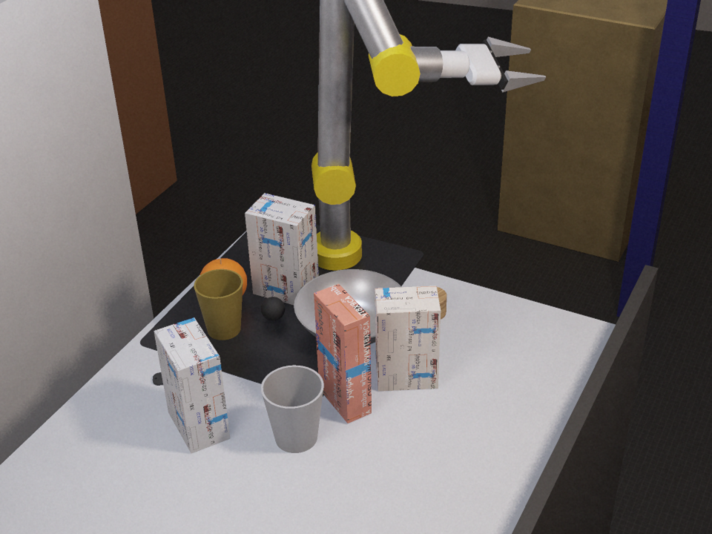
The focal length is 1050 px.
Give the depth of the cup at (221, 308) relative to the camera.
1.65 m.

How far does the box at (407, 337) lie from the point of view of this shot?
1.53 m.

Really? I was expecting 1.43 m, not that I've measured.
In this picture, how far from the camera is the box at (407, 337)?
1.53 m.

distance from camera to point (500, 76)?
1.62 m.

